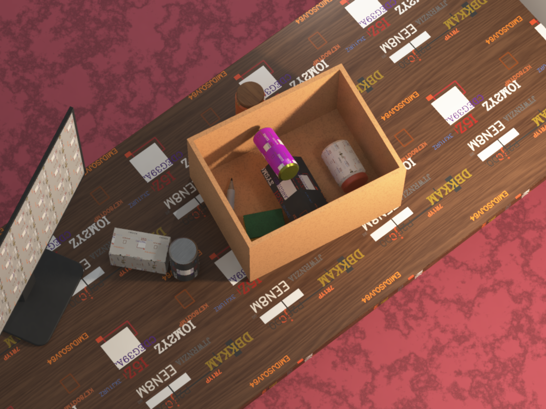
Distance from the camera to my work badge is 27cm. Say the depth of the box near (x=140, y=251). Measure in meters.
Roughly 4.82 m
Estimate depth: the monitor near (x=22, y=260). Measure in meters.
Roughly 4.64 m
